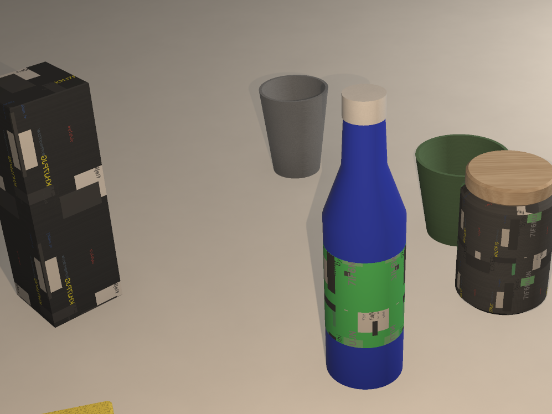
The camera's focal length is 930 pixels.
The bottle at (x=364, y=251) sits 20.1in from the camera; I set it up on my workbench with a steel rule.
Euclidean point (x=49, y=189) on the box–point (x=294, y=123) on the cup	9.6in.
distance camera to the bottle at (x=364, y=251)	20.1in.
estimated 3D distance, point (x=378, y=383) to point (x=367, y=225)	4.4in.
